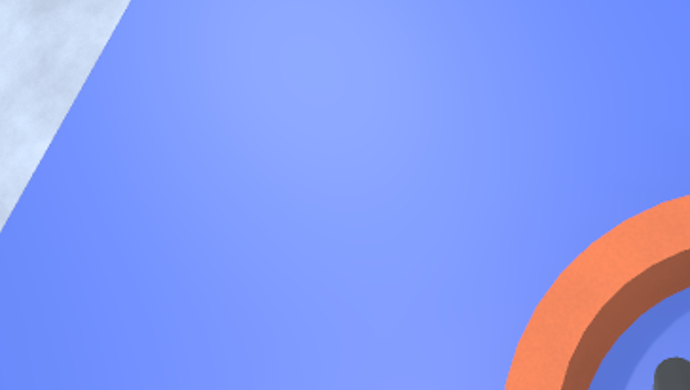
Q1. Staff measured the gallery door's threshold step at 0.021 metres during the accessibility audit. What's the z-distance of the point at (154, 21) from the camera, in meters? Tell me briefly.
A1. Close to 0.347 metres.

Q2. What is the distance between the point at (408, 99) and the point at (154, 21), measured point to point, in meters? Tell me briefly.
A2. About 0.08 metres, straight-line.

